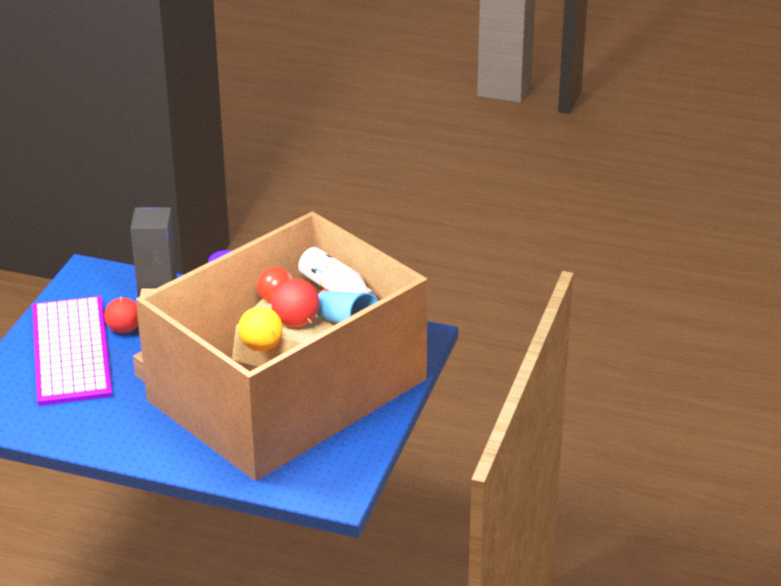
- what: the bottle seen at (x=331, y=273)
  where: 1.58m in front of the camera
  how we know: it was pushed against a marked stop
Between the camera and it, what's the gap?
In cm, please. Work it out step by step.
Depth ≈ 158.0 cm (as stated)
Answer: 158.0 cm
